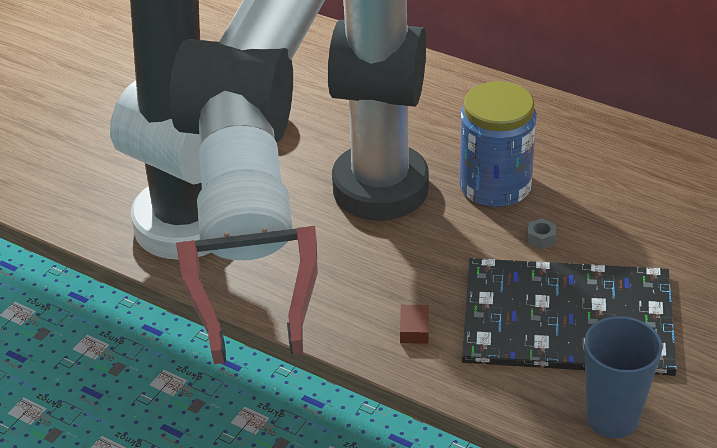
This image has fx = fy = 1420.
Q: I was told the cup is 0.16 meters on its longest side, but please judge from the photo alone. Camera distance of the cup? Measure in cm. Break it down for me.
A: Physical span ≈ 12.7 cm
Edges: (623, 316), (623, 437)
Span in pixels = 437 - 316 = 121 px
Distance = focal length * physical span / span in pixels = 1420 * 12.7 / 121 = 149.0 cm
